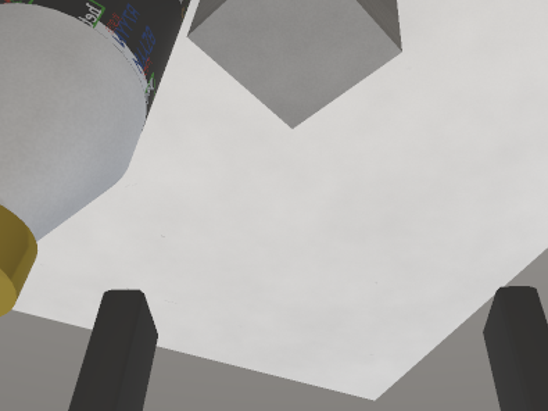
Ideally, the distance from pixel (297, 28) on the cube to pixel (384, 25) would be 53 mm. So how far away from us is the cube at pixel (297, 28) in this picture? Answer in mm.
roughly 211 mm
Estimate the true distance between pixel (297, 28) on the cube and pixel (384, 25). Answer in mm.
roughly 31 mm
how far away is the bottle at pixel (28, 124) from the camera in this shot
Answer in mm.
roughly 146 mm
